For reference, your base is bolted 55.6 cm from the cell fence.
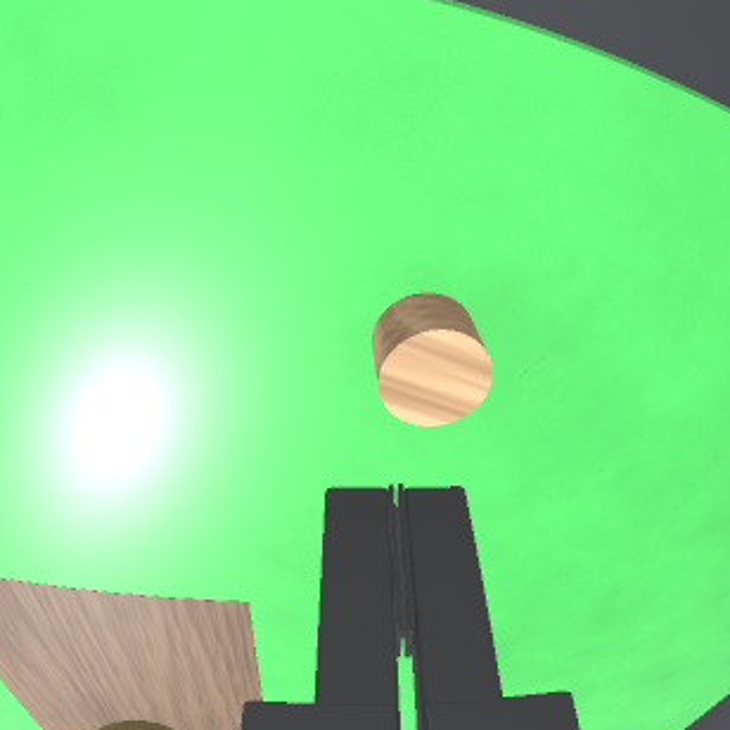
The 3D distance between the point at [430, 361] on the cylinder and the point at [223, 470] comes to 10.4 cm.
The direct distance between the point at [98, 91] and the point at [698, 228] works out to 20.9 cm.
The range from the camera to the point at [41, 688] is 34.9 cm.
